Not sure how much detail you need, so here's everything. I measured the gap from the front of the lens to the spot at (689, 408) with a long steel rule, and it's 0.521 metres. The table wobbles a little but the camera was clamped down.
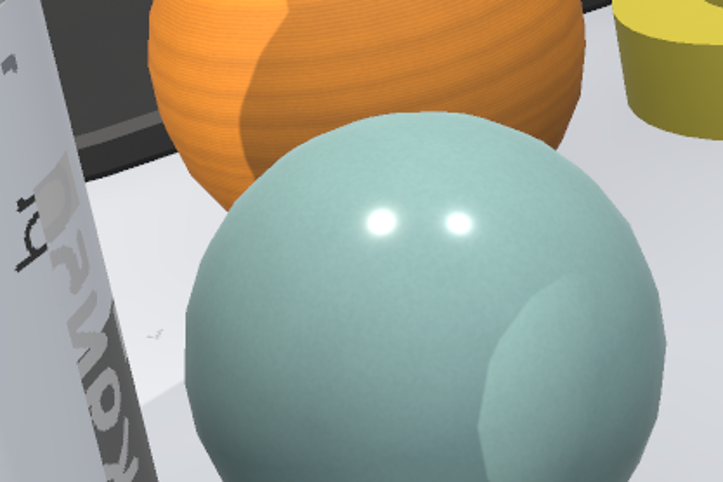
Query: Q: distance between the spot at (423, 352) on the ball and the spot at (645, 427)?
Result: About 0.045 metres
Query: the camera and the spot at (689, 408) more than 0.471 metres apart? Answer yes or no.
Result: Yes
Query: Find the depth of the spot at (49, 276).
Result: About 0.38 metres
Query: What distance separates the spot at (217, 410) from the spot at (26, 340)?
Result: About 0.08 metres
